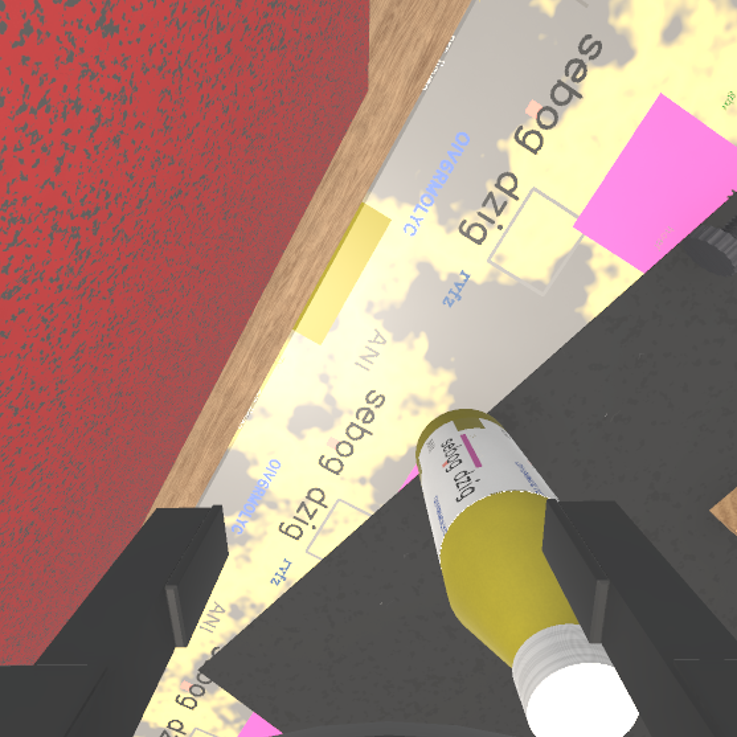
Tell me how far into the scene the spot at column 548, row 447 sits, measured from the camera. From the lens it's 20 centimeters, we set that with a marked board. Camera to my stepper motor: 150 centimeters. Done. 20 centimeters
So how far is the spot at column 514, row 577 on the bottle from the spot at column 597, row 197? About 14.1 centimeters
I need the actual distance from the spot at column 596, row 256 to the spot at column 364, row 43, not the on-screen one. About 49.2 centimeters
